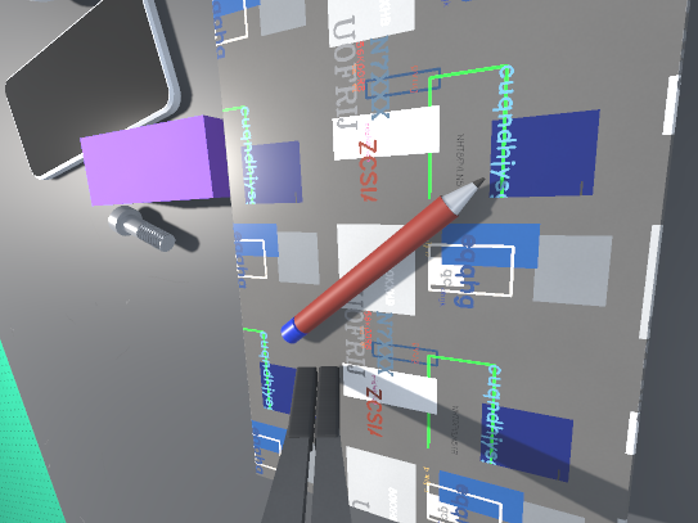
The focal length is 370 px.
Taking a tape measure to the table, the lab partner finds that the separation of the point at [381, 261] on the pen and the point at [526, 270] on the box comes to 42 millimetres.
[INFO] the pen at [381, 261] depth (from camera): 117 millimetres
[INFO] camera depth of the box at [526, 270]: 109 millimetres
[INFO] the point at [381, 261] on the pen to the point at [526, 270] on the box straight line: 42 millimetres
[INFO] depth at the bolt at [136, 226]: 225 millimetres
